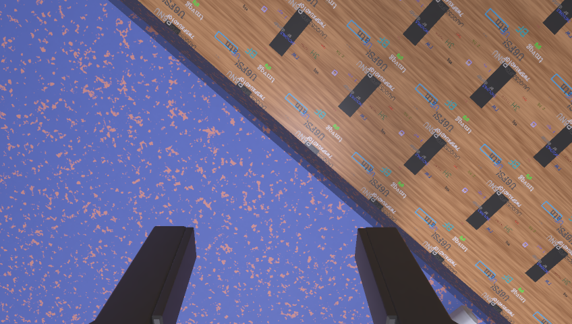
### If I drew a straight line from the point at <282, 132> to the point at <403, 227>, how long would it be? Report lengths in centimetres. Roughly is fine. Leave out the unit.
86

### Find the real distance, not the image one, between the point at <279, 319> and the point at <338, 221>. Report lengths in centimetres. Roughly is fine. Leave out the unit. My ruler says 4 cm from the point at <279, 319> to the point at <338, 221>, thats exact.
4

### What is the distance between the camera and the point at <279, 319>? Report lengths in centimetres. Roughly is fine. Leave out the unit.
13

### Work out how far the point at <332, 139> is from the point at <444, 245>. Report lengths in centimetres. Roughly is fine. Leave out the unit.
35

